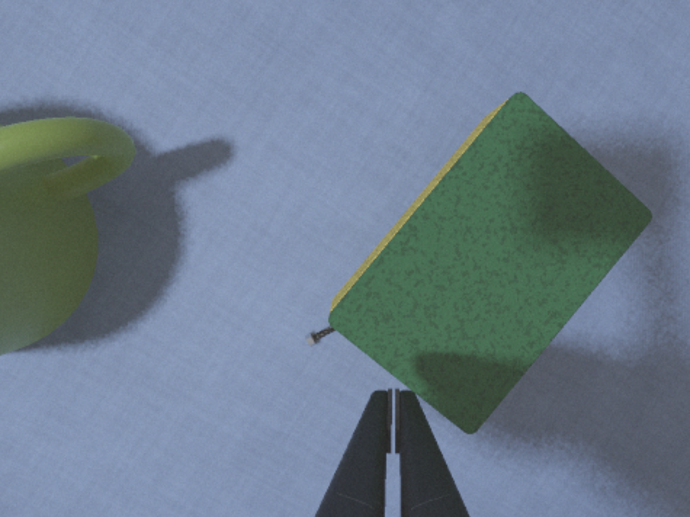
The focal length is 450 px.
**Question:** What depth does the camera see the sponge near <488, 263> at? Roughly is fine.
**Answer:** 15 centimeters.

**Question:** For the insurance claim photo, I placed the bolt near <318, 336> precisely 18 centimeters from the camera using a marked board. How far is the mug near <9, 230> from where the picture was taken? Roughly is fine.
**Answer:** 14 centimeters.

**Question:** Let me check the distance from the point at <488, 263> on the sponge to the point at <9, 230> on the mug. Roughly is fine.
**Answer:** 14 centimeters.

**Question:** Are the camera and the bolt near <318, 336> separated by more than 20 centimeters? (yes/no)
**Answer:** No.

